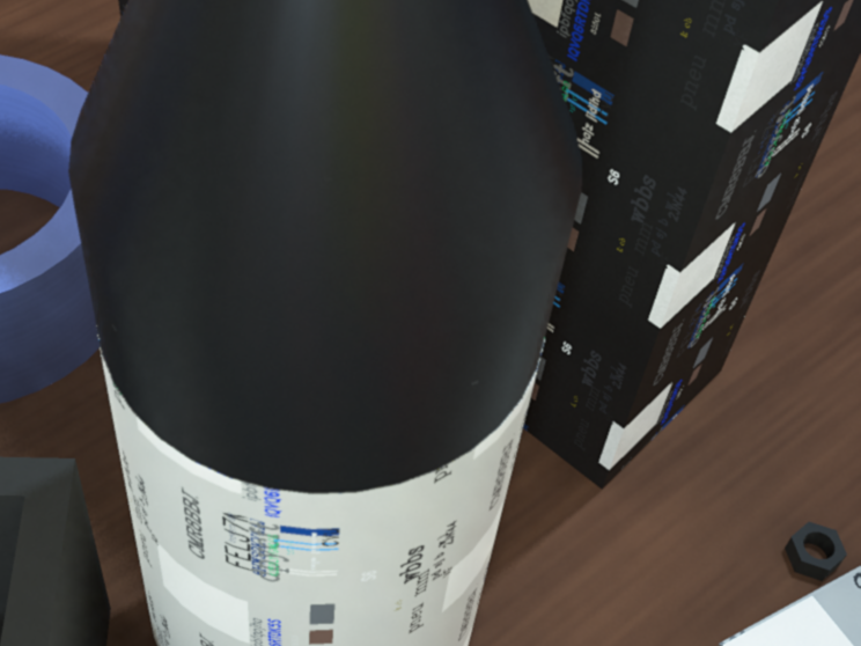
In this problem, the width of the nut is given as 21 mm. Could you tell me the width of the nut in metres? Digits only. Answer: 0.021
